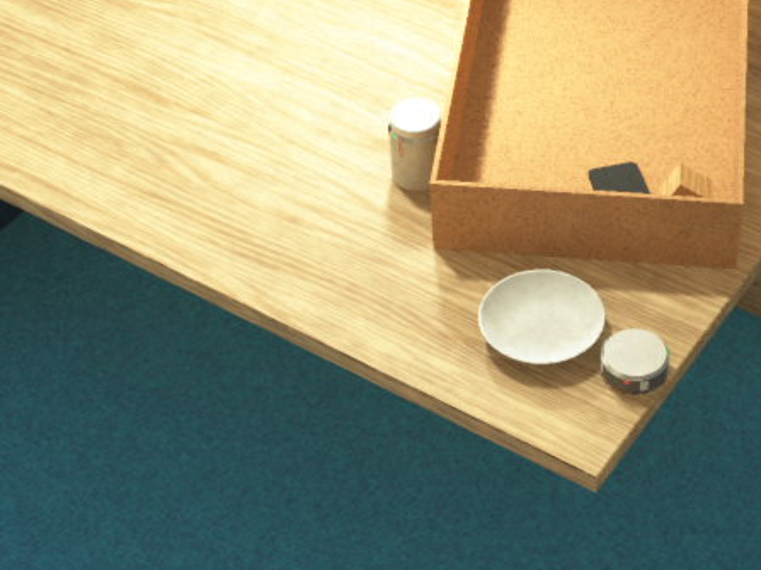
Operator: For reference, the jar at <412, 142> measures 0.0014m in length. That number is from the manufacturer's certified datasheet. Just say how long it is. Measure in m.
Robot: That 0.0014m doesn't fit this picture. I'd estimate 0.12m.
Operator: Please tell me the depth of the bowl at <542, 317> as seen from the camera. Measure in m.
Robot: About 2.45m.
